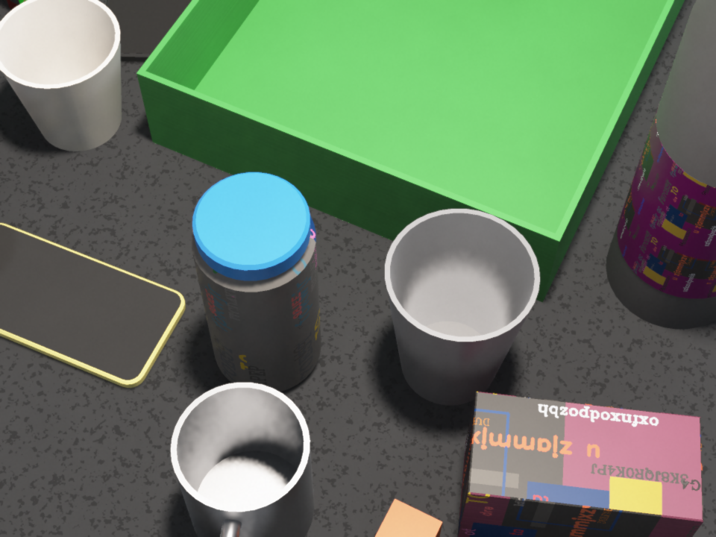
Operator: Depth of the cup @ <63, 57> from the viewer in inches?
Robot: About 33.6 in
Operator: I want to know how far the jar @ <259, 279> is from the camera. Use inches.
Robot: About 24.9 in
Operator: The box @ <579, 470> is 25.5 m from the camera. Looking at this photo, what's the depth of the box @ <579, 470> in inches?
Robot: I think there's been a mix-up: it looks like 25.5 in, not 25.5 m.
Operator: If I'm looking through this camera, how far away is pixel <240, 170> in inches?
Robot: About 32.7 in
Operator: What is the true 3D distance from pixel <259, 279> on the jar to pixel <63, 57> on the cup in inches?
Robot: About 12.3 in
